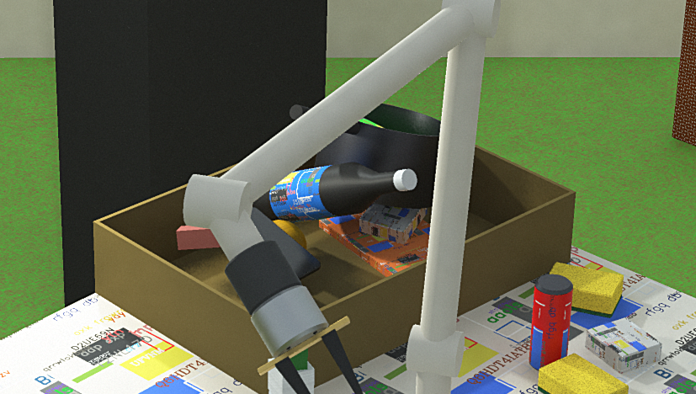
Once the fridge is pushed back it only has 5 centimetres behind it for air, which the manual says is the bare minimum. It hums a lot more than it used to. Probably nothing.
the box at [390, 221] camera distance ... 345 centimetres
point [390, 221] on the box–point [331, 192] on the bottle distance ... 21 centimetres
